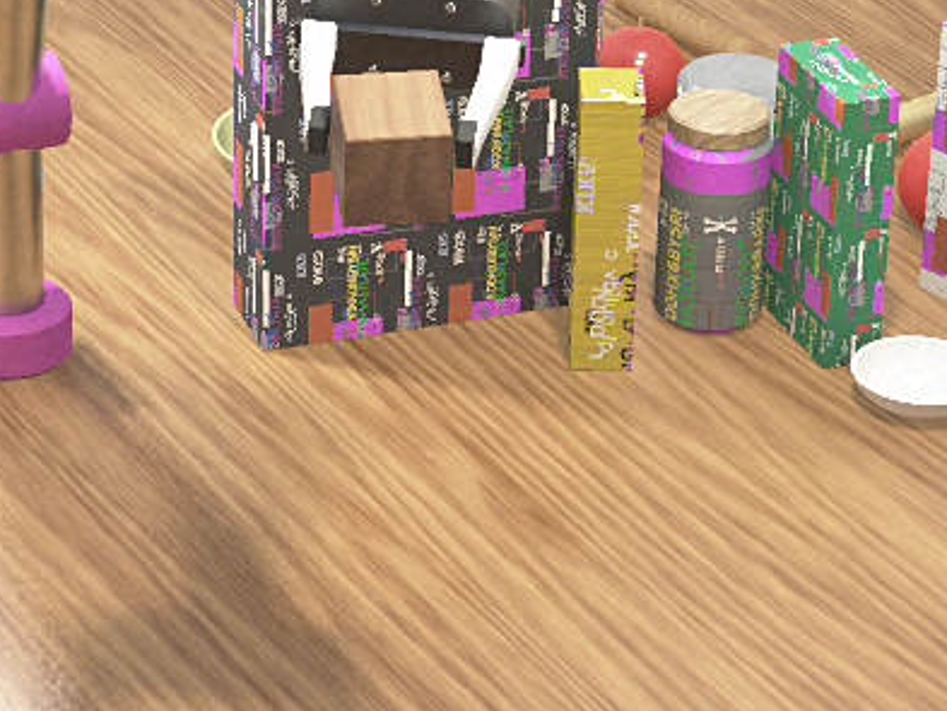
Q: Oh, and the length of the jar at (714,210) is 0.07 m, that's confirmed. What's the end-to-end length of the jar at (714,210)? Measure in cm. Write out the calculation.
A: Real size ≈ 7.0 cm, as given
No estimate is needed, so the answer is 7.0 cm.
